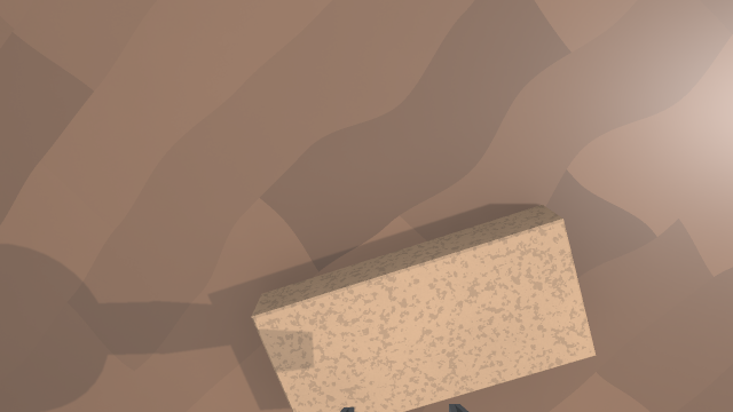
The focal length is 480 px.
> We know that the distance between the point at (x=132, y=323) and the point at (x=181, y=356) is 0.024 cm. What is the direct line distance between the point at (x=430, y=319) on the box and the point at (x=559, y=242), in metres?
Roughly 0.054 meters
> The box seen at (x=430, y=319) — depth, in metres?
Roughly 0.177 meters
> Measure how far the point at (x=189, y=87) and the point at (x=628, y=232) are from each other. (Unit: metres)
Roughly 0.179 meters
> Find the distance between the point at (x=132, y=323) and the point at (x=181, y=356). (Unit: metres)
Roughly 0.024 meters. The 0.024 cm figure must have the wrong number or unit.
